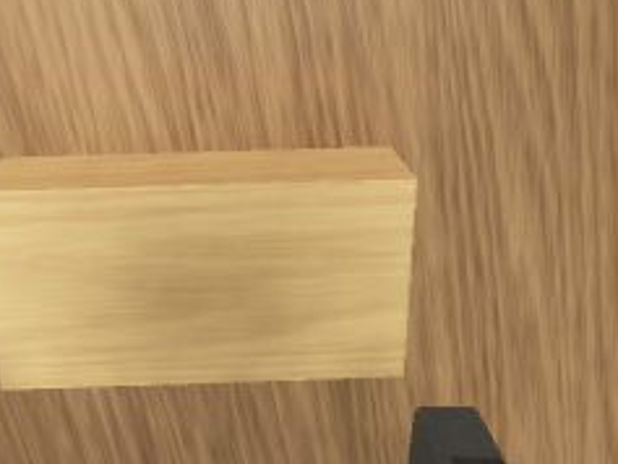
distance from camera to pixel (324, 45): 7.5 inches
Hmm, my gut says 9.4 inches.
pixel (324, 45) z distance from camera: 7.5 inches
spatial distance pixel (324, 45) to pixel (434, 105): 1.4 inches
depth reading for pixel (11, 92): 7.3 inches
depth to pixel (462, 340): 9.3 inches
